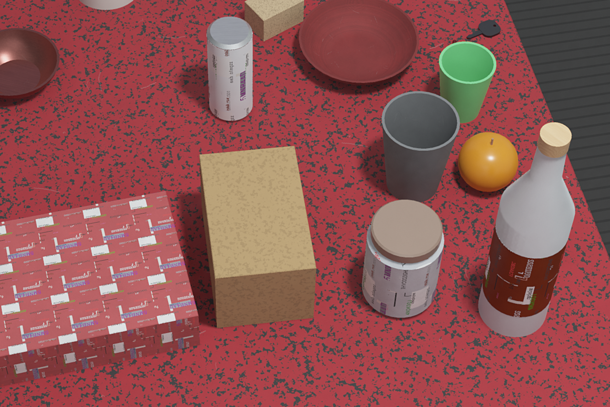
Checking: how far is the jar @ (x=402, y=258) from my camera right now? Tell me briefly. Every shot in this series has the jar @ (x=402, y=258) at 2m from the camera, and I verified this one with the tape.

The camera is 2m from the jar @ (x=402, y=258).

